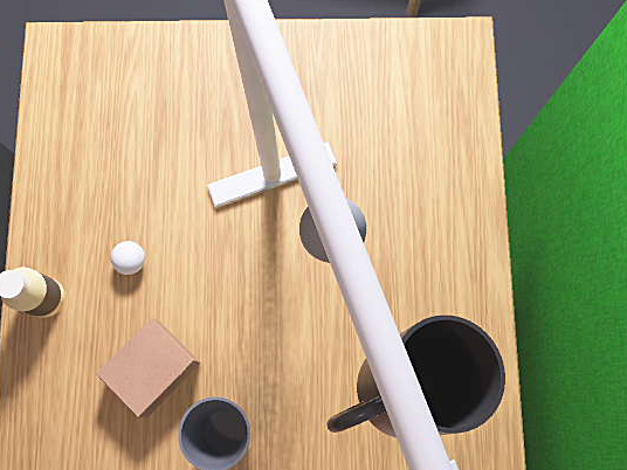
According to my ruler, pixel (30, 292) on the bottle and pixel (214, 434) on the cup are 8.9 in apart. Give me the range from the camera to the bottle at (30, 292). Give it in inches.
27.8 in
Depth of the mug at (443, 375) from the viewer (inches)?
18.4 in
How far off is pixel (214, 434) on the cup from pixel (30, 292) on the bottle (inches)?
8.9 in
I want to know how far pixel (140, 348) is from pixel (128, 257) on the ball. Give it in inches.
3.7 in
